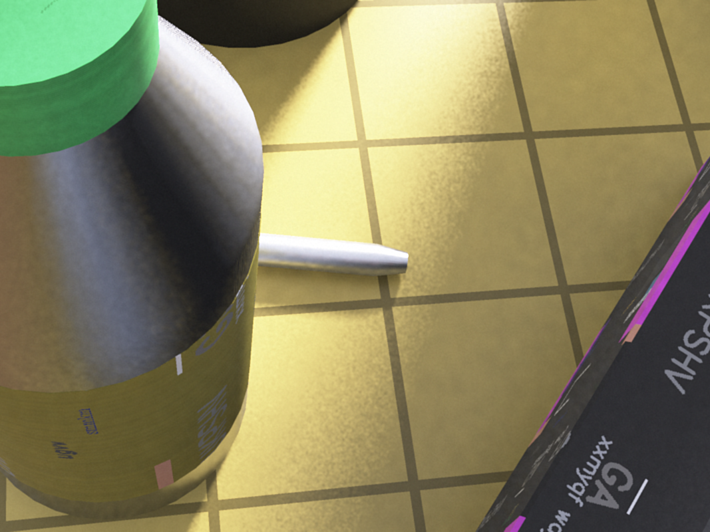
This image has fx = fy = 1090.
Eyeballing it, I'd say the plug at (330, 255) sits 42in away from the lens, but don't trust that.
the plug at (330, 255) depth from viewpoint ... 9.4in
